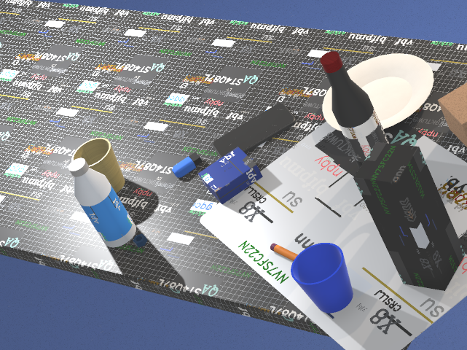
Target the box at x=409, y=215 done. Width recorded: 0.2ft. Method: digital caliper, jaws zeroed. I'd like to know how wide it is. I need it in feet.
0.2ft
